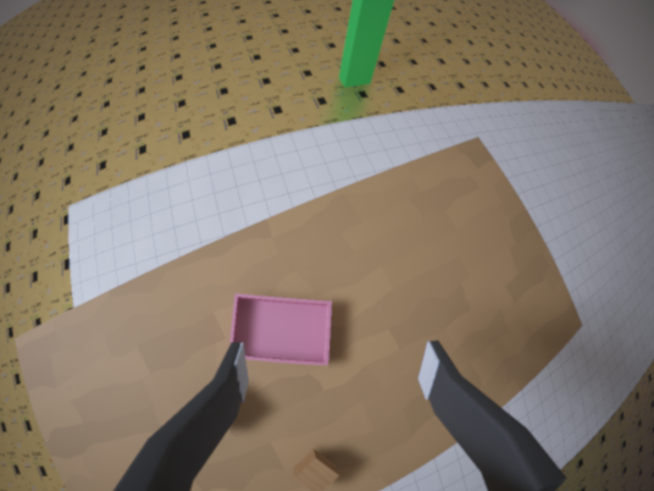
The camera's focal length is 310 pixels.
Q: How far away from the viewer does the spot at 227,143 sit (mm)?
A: 1276 mm.
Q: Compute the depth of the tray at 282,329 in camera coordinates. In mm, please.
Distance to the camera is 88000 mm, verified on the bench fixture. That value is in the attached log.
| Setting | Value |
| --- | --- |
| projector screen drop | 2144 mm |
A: That 88000 mm doesn't fit this picture. I'd estimate 290 mm.
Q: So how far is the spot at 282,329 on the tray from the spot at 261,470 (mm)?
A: 148 mm.
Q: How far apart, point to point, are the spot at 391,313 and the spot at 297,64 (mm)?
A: 1589 mm.
